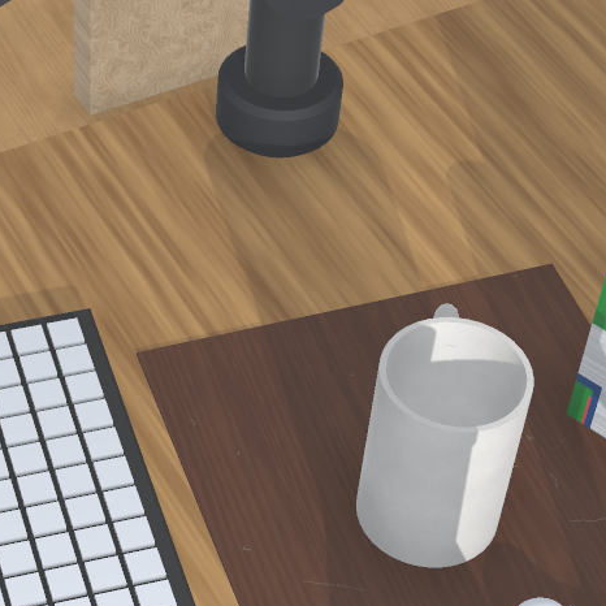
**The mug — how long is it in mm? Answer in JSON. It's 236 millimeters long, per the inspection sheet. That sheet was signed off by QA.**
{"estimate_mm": 236}

